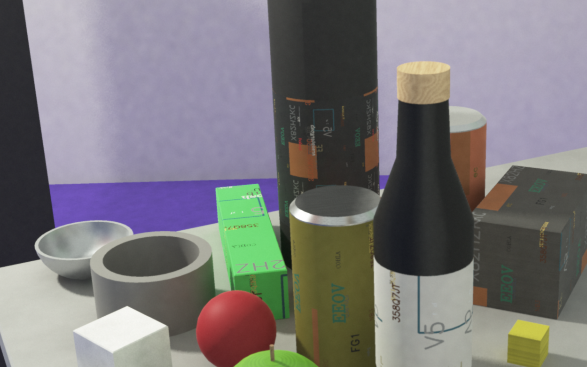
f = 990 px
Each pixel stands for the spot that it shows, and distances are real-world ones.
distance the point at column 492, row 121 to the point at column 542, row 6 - 44.7 centimeters.
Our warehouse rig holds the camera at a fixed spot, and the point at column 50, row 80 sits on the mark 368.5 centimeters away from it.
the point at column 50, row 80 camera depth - 368.5 centimeters.
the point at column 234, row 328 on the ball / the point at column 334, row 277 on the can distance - 8 centimeters.
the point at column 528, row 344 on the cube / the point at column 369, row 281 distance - 12.4 centimeters.
